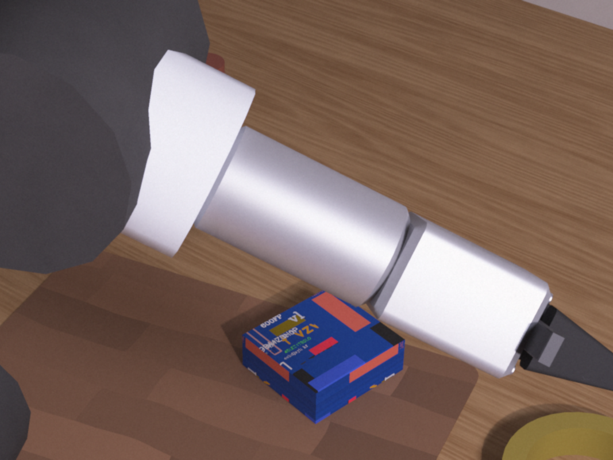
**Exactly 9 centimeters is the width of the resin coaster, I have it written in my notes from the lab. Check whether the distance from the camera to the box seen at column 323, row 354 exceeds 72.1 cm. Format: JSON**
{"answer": true}

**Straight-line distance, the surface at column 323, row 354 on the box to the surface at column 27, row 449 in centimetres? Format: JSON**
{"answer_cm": 19.8}

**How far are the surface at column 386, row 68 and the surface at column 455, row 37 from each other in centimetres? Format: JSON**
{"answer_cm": 9.1}

